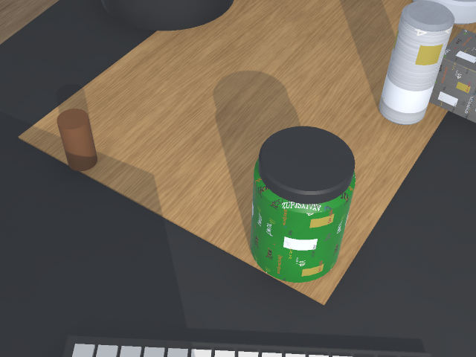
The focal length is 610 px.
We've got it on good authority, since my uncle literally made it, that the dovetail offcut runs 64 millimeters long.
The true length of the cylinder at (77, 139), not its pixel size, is 66 millimeters.
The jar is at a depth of 476 millimeters.
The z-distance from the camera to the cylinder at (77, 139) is 614 millimeters.
